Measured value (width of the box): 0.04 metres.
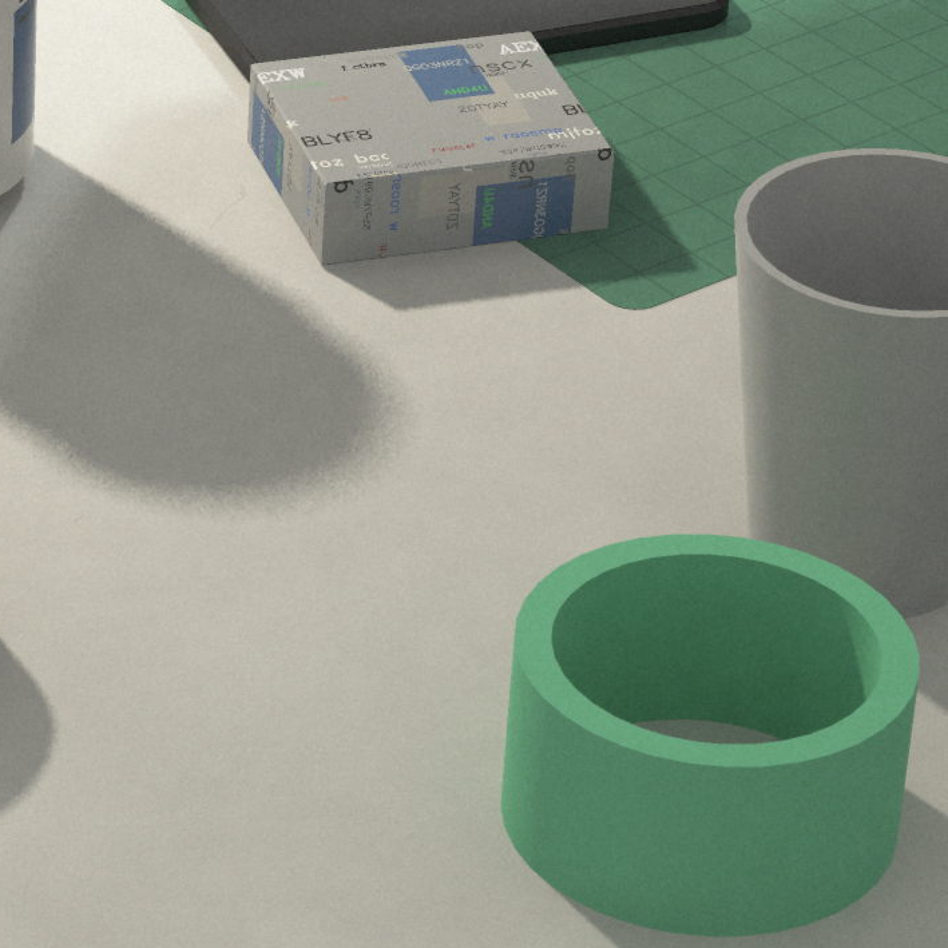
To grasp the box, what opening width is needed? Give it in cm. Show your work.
Real span ~ 4.0 cm (your figure)
There's nothing to calculate: the width is 4.0 cm.
